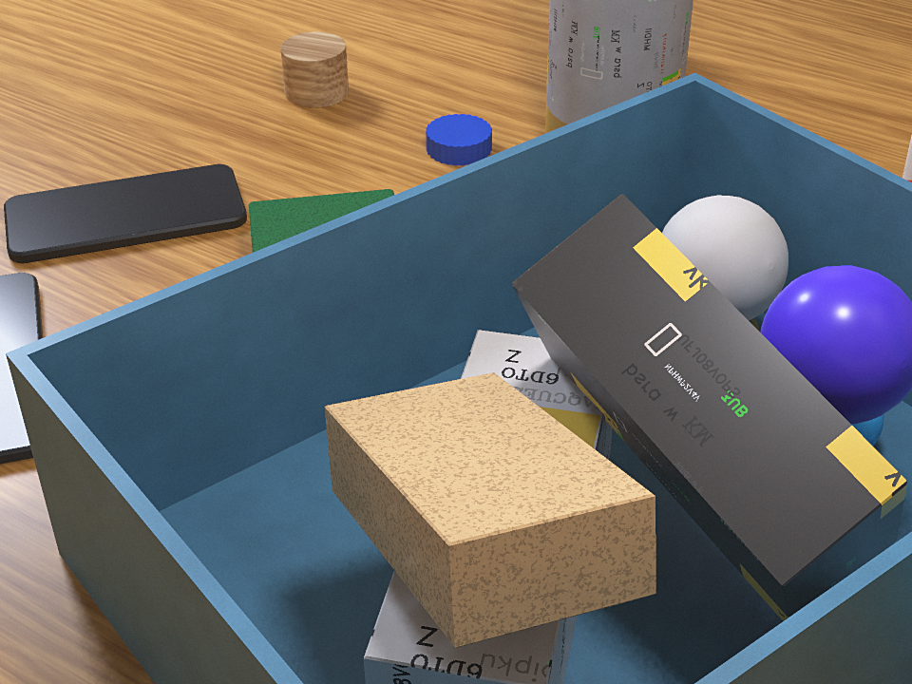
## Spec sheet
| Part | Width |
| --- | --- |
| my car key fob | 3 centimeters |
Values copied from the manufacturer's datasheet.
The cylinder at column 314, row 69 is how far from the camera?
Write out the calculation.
Physical size ≈ 4.5 cm
Opposite edges: (283, 72), (347, 66)
Apparent size = sqrt((347 - 283)^2 + (72 - 66)^2) = 64 px
Focal length ≈ 1380 px
Depth = focal length * physical size / apparent size = 1380 * 4.5 / 64 = 97.0 cm
